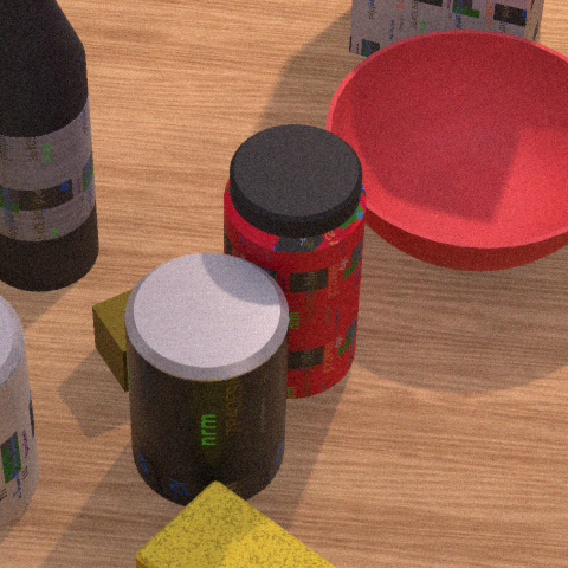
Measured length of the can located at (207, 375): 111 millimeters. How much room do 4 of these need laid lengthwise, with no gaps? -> 444 millimeters
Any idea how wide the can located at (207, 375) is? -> 72 millimeters
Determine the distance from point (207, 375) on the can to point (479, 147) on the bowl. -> 296 millimeters
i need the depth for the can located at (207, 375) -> 935 millimeters
